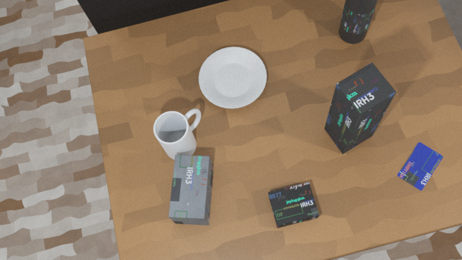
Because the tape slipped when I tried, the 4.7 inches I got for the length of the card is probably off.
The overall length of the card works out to 3.3 inches.
